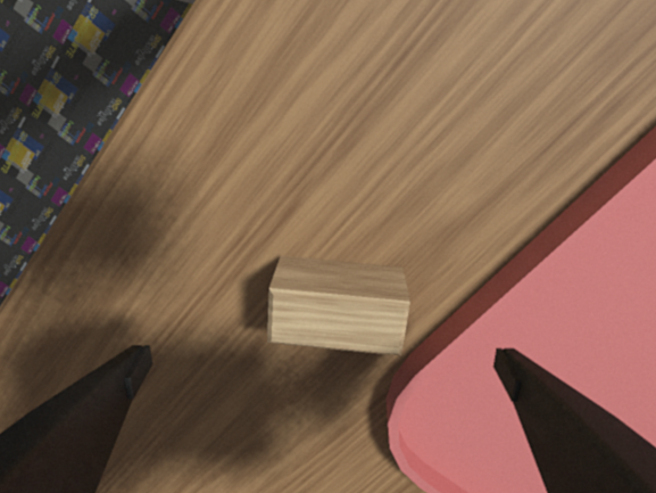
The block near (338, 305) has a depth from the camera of 6 inches.
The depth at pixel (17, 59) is 39 inches.
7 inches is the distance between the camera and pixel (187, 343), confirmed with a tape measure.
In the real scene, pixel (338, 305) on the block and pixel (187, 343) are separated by 3 inches, point to point.
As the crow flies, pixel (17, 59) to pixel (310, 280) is 43 inches.
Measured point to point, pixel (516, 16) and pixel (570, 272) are 3 inches apart.
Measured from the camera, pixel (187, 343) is 7 inches away.
